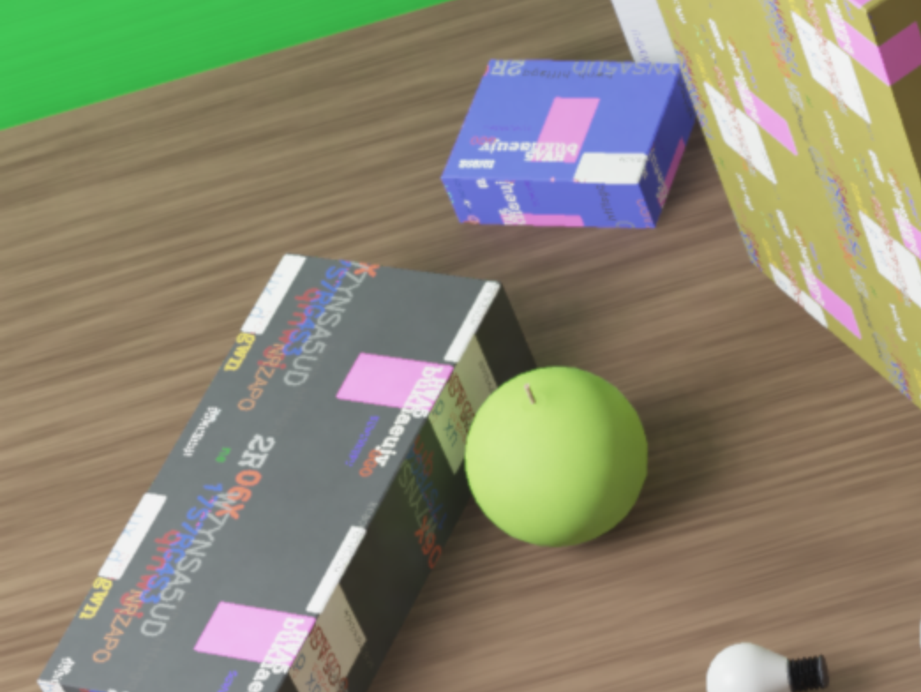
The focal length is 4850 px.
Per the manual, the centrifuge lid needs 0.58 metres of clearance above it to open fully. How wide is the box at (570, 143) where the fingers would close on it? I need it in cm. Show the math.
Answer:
Depth ≈ 212.7 cm
Opposite edges: (457, 140), (686, 146)
Span in the image = √((686 - 457)² + (146 - 140)²) = 229 px
Actual span = depth · span in the image / focal length = 212.7 · 229 / 4850 = 10.0 cm
